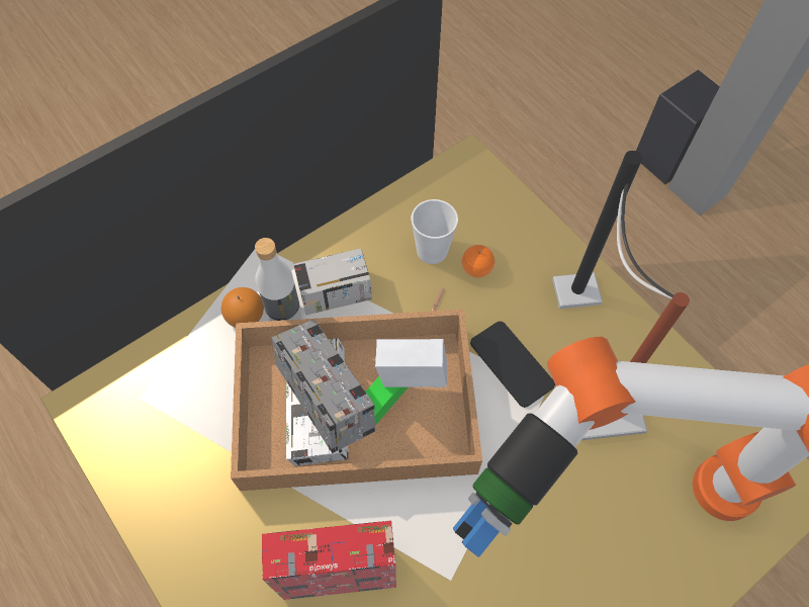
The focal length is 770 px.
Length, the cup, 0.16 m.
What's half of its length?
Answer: 0.08 m
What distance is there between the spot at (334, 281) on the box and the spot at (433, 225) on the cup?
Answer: 0.31 m
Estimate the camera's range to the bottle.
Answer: 1.68 m
